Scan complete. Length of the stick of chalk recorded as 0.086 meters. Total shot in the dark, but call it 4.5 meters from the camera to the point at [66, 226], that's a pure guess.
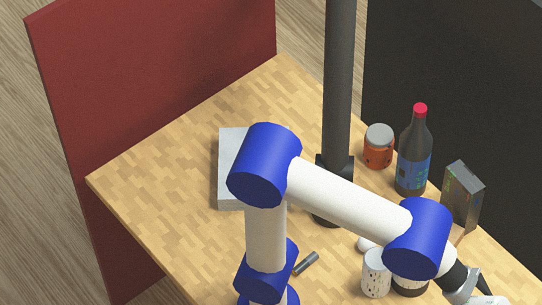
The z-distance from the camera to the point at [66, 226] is 3.4 meters.
